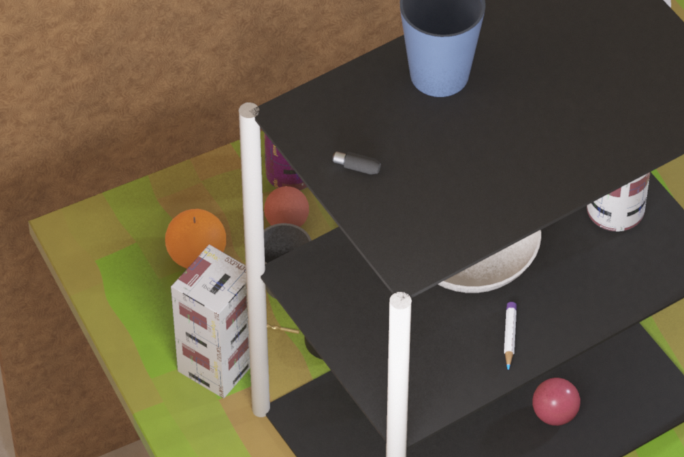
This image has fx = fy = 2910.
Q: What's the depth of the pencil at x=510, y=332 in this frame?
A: 323 cm
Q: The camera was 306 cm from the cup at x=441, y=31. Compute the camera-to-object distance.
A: 306 cm
